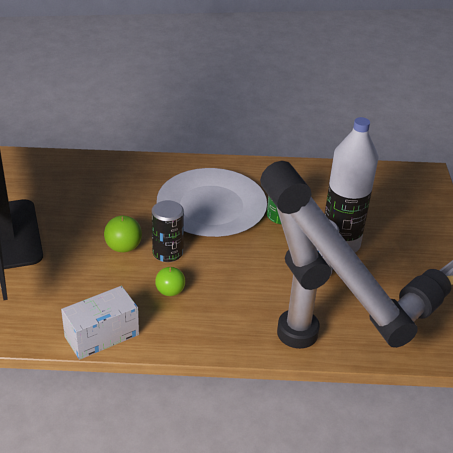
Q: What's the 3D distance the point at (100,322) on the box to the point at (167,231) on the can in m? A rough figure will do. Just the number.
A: 0.3
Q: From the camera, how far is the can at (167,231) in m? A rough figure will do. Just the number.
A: 1.7
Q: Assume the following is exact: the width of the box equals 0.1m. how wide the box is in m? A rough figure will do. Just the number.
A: 0.1
